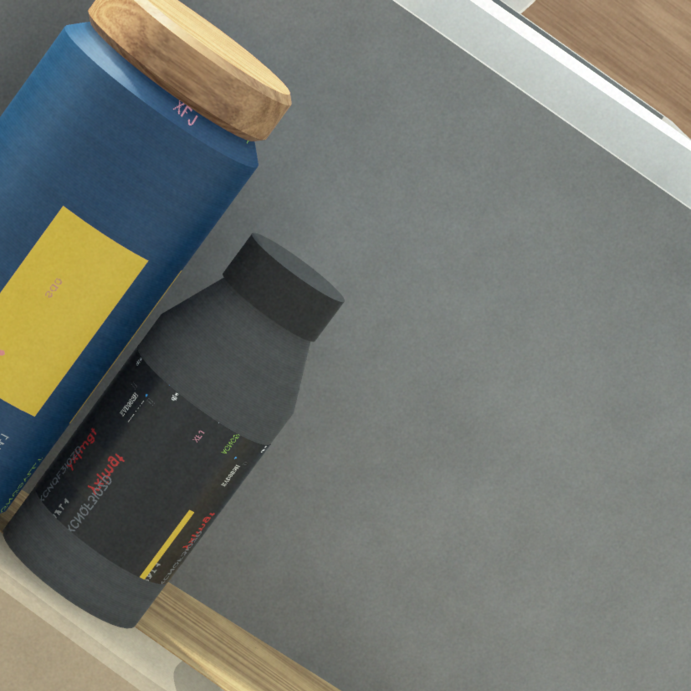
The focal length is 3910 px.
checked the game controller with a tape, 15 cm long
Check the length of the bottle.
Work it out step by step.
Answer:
Depth ≈ 101.9 cm
Edges: (58, 592), (302, 261)
Apparent size = √((302 - 58)² + (592 - 261)²) = 411 px
Physical size = depth × apparent size / focal length = 101.9 × 411 / 3910 = 10.7 cm
